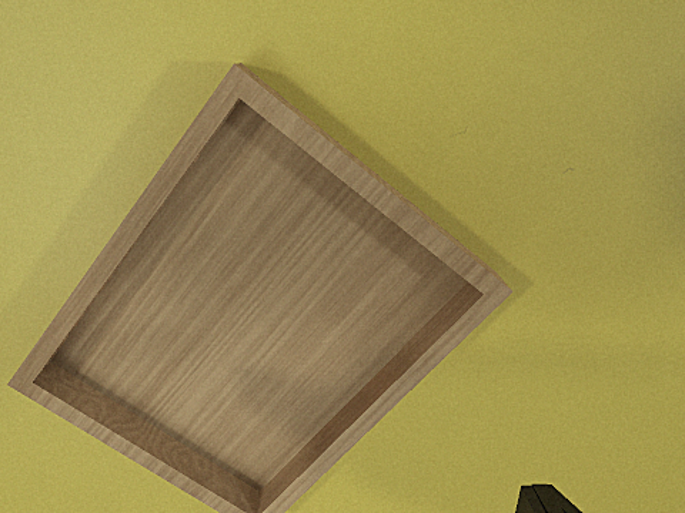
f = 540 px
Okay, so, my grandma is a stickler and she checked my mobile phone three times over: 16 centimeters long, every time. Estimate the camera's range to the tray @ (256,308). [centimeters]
16.2 centimeters

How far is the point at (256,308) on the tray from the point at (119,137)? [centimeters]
6.3 centimeters

